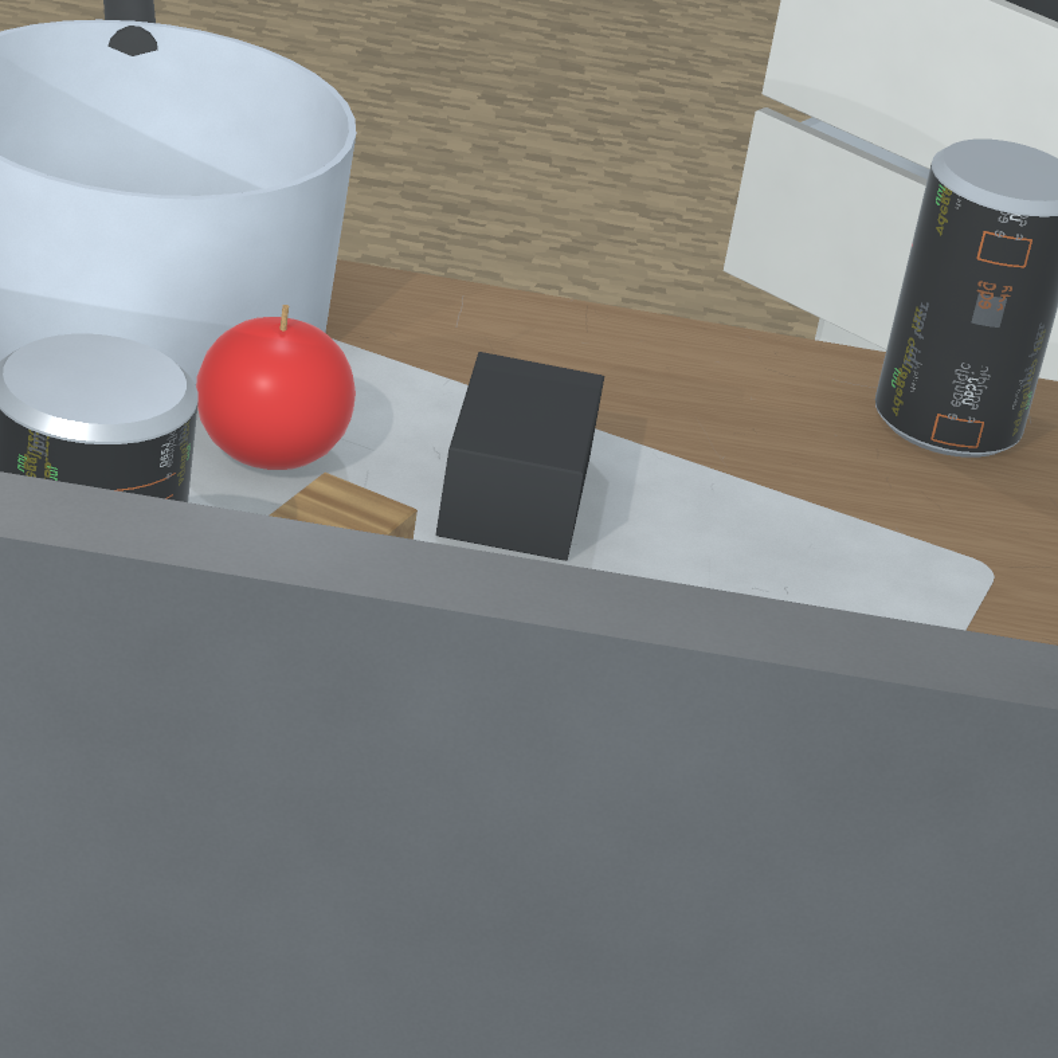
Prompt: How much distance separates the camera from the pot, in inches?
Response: 50 inches.

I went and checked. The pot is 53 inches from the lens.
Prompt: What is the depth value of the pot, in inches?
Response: 53 inches.

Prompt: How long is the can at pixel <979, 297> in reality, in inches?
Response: 6 inches.

